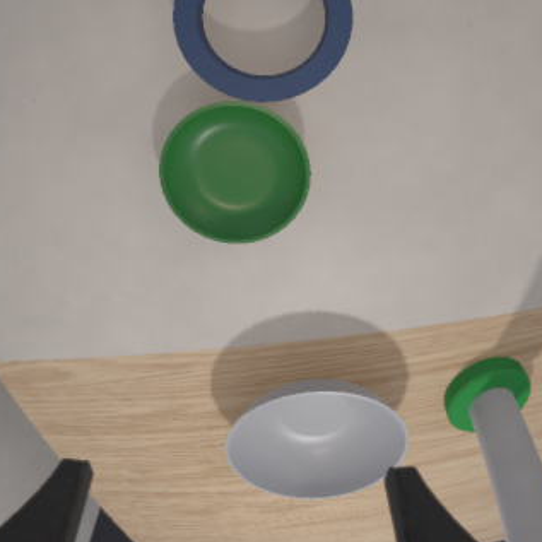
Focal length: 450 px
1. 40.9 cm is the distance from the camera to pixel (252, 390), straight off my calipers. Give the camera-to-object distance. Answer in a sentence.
I'll go with the given 40.9 cm.
